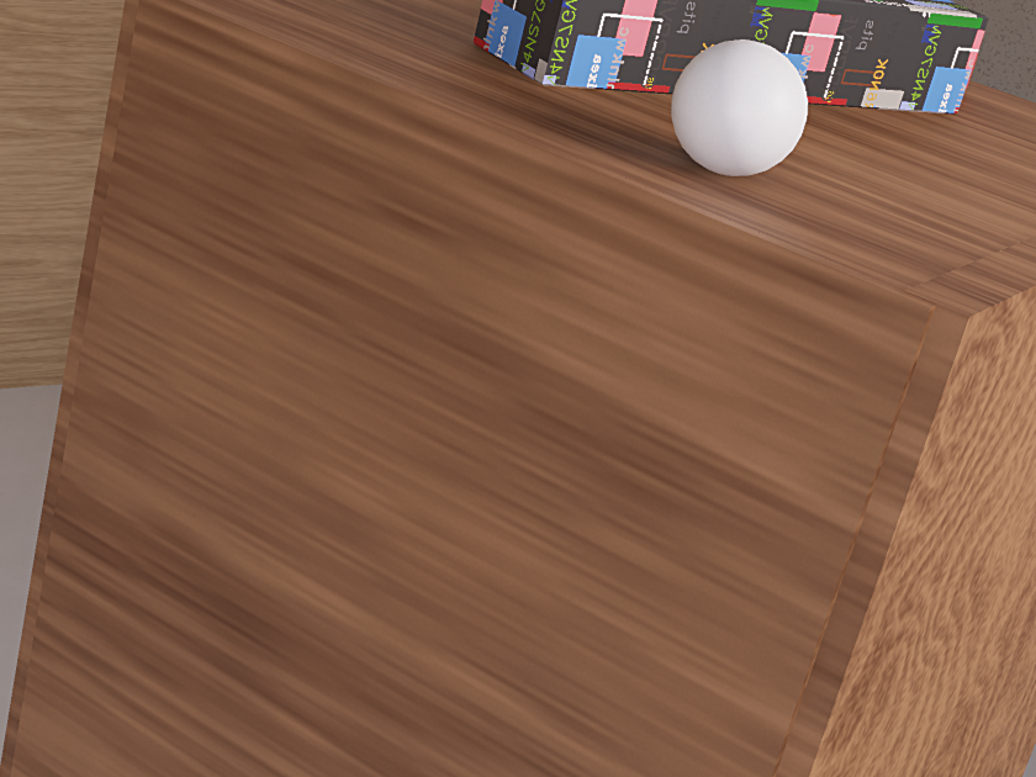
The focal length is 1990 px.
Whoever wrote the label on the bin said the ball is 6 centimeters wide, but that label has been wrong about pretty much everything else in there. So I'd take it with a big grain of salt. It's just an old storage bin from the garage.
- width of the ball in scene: 4 centimeters
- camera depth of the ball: 55 centimeters
